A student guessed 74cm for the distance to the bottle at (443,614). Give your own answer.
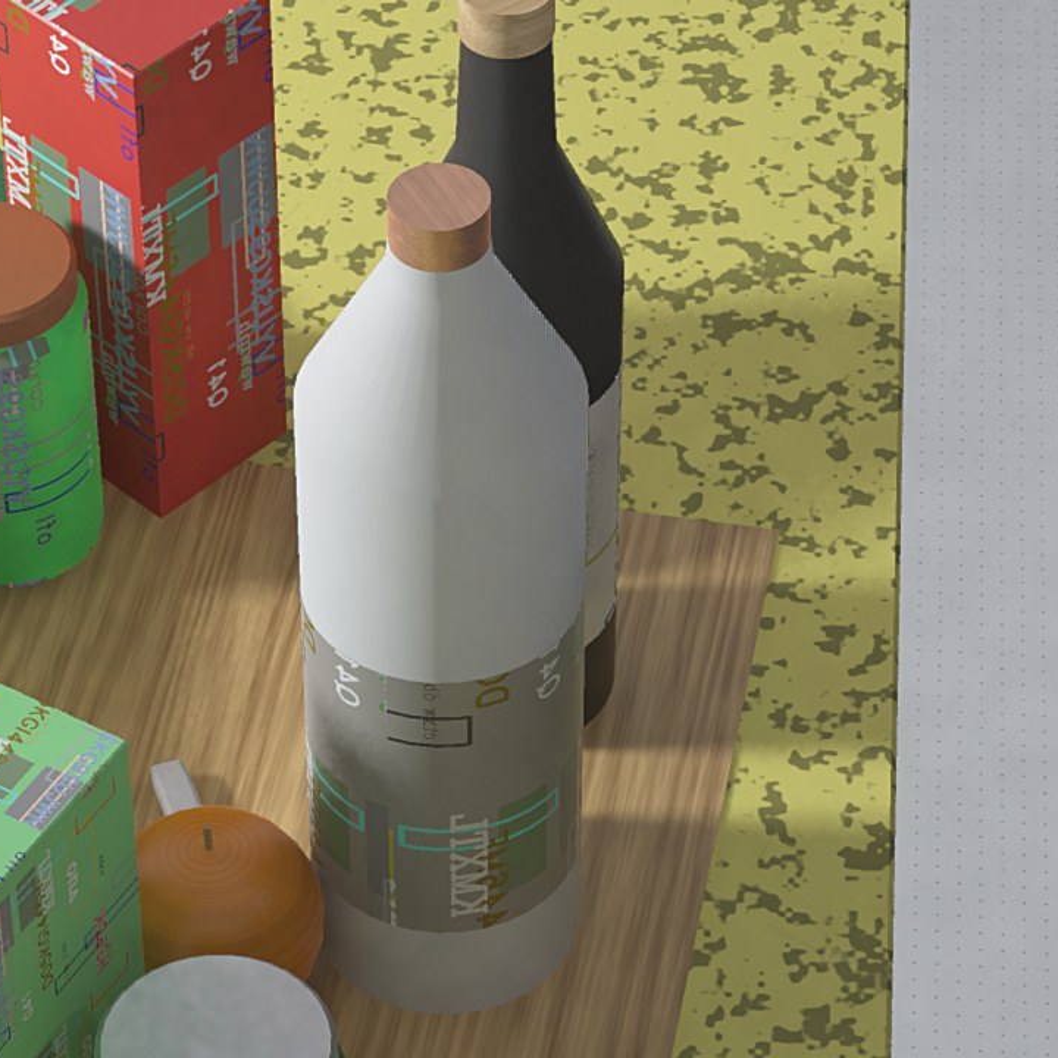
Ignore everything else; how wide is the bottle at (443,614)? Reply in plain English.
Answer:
Maybe 9cm.
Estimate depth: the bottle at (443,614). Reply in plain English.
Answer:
Roughly 150cm from the viewpoint.
